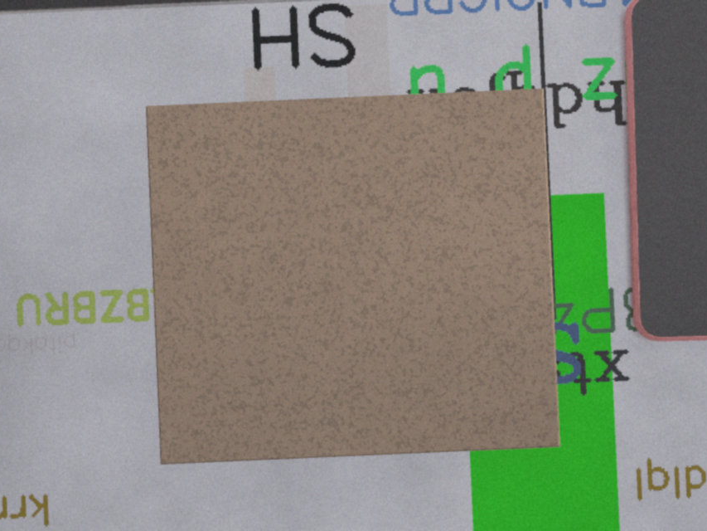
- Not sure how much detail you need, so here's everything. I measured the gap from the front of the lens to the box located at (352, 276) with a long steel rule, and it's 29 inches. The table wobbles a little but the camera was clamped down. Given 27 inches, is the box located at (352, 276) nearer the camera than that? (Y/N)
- N.
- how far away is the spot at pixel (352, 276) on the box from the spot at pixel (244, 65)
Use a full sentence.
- As the crow flies, the spot at pixel (352, 276) on the box to the spot at pixel (244, 65) is 5 inches.
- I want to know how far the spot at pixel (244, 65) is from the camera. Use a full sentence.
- The camera sees the spot at pixel (244, 65) at a depth of 31 inches.
